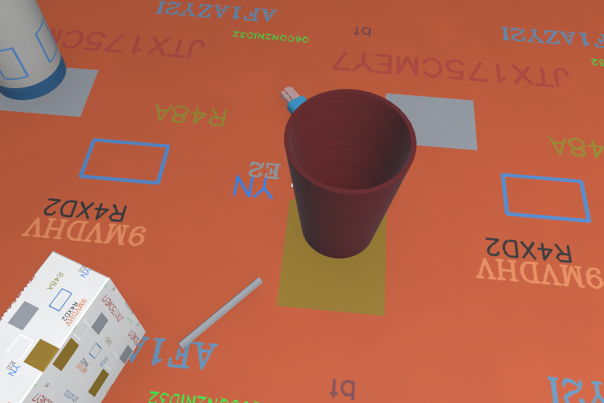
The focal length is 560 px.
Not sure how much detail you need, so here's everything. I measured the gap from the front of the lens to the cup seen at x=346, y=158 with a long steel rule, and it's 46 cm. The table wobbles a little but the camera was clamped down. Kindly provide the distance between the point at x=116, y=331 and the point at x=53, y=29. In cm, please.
38.1
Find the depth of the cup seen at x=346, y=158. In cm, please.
46
